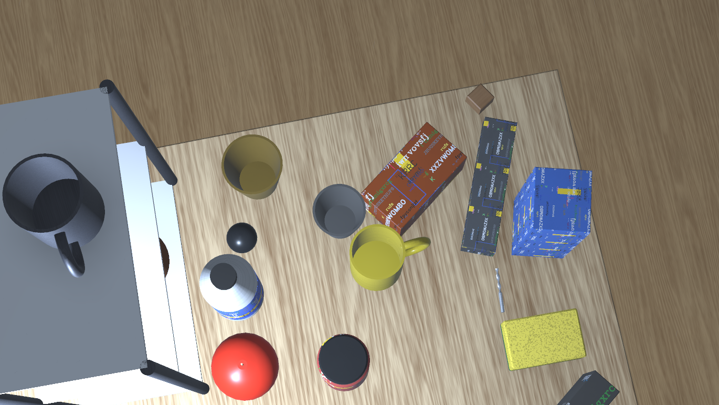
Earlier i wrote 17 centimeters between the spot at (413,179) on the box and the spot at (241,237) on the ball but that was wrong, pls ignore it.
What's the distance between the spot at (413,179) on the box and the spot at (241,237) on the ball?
About 23 centimeters.
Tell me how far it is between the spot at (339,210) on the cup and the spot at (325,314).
About 14 centimeters.
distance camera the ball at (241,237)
About 162 centimeters.
